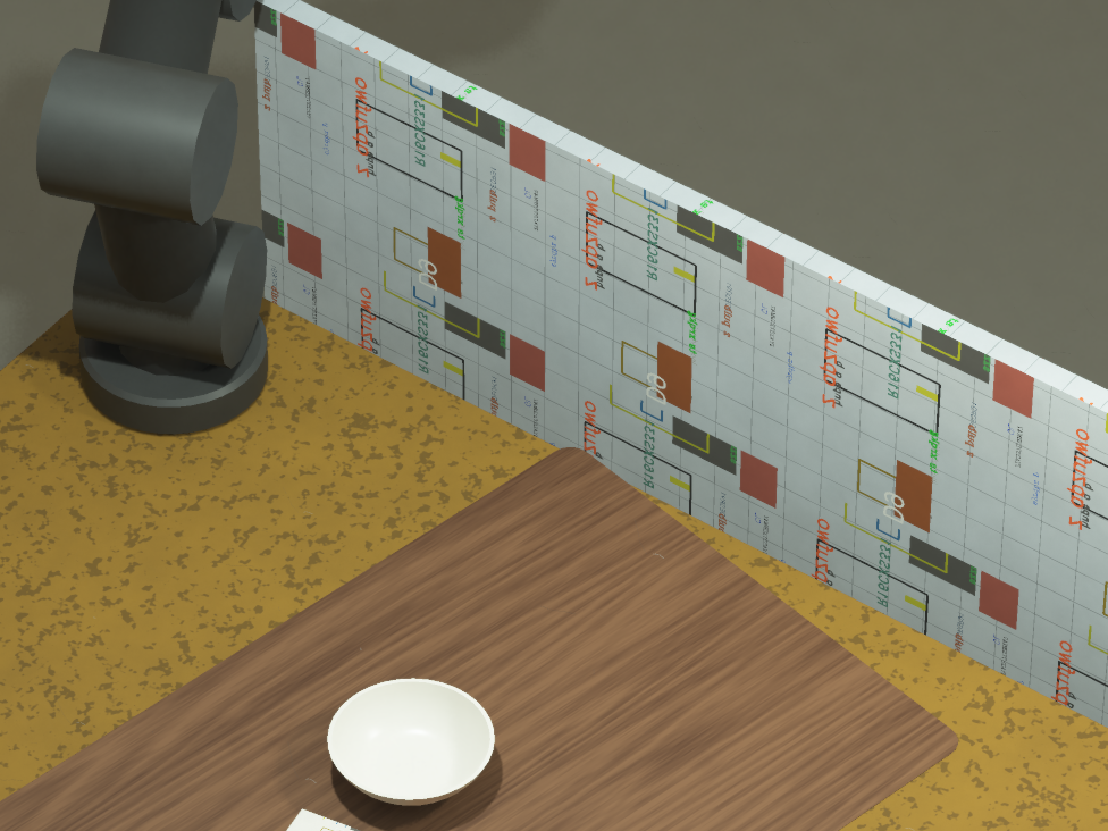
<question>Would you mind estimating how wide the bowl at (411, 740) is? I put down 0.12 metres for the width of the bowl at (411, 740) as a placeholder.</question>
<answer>~0.11 metres</answer>
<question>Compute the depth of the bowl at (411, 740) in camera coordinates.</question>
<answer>~4.69 metres</answer>
